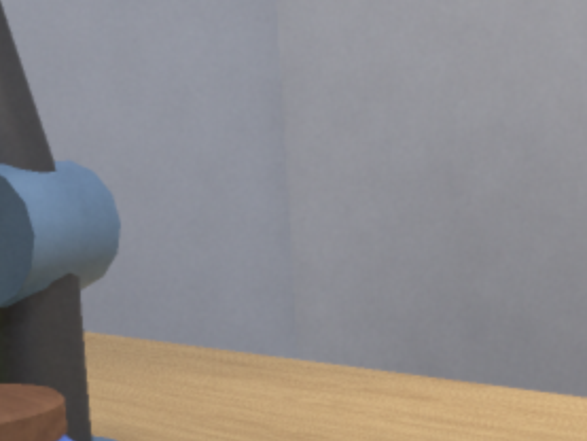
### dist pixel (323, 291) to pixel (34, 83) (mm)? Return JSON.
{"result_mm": 1019}

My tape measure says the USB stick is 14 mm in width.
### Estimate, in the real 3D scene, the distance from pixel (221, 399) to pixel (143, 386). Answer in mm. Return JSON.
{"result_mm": 105}

